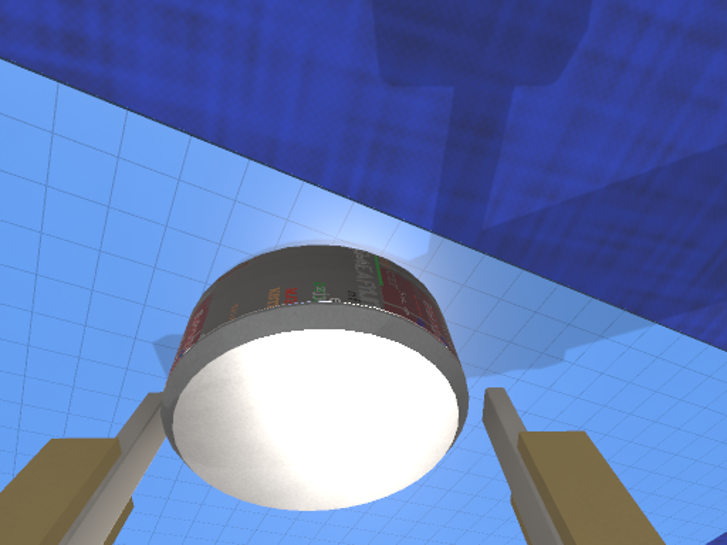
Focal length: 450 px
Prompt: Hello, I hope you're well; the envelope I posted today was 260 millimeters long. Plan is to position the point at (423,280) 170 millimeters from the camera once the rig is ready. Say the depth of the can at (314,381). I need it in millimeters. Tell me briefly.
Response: About 112 millimeters.

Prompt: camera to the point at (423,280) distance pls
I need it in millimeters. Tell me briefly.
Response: Looks like 141 millimeters.

